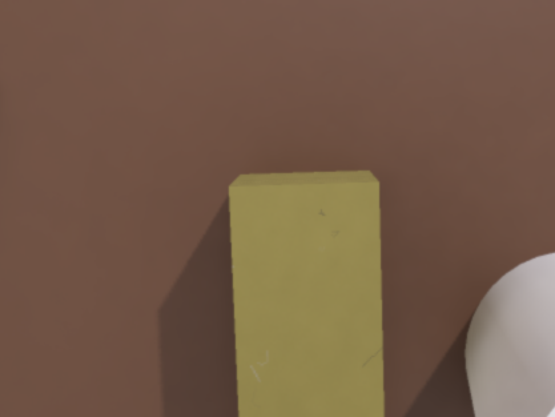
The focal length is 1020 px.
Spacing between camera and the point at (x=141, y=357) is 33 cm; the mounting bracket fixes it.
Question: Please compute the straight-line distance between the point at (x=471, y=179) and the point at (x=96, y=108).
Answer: 12 cm.

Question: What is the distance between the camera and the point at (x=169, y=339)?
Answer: 32.9 cm.

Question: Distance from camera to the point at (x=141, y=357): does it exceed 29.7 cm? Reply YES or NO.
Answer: YES.

